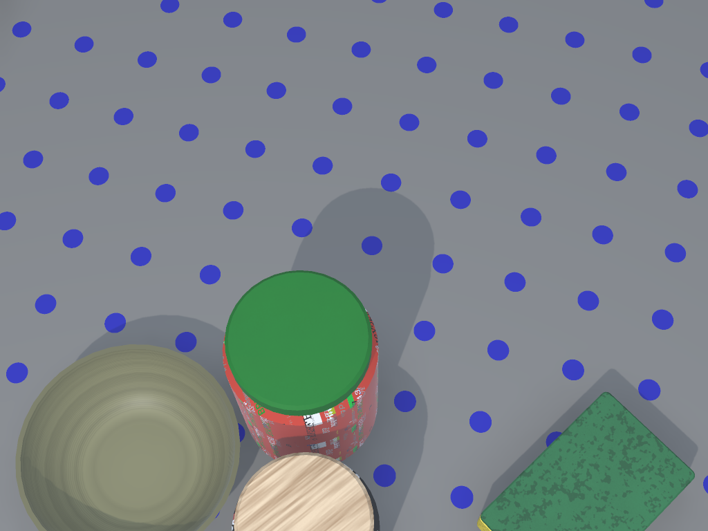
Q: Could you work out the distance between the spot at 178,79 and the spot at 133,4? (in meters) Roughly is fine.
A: approximately 0.08 m
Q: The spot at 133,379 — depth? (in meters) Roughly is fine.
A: approximately 0.7 m
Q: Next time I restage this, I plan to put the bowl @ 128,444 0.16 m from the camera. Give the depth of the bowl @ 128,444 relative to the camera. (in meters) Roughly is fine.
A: approximately 0.7 m
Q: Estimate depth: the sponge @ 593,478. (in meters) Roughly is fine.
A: approximately 0.66 m
